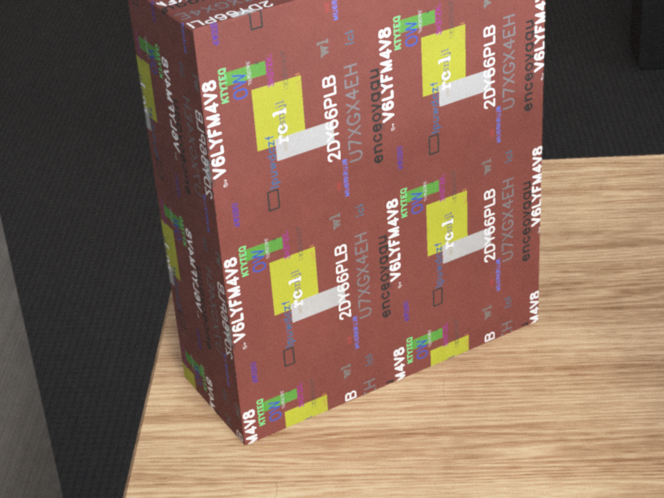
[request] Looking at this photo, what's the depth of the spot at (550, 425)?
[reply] The depth is 62.4 cm.
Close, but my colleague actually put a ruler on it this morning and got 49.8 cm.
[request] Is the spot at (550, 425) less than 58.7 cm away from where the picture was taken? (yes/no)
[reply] yes
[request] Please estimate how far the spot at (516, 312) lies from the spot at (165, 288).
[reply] 109.3 cm
